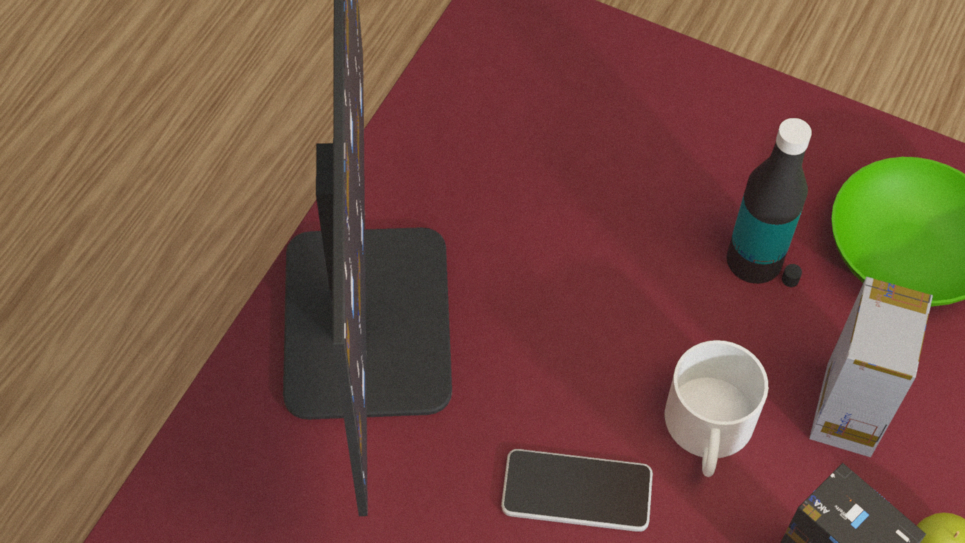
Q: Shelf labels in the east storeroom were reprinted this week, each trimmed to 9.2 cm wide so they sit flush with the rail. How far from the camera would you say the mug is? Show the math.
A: Real span: about 11.4 cm
Edges: (672, 437), (758, 360)
Span in the image = sqrt((758 - 672)^2 + (437 - 360)^2) = 115 px
Focal length: about 1520 px
Depth = focal length * real span / span in the image = 1520 * 11.4 / 115 = 150.7 cm
